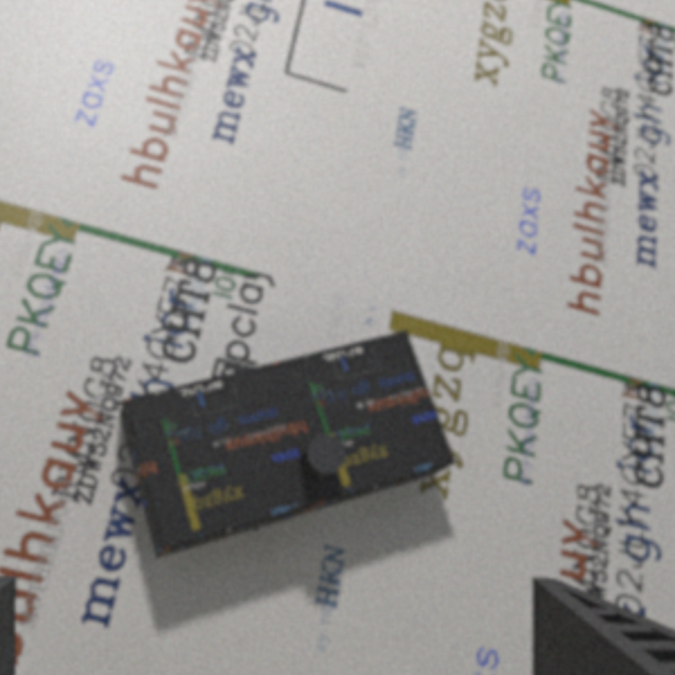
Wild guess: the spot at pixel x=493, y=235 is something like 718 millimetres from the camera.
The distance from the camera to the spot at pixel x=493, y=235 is 528 millimetres.
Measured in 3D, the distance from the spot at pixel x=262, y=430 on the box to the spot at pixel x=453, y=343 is 119 millimetres.
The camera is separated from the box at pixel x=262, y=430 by 431 millimetres.
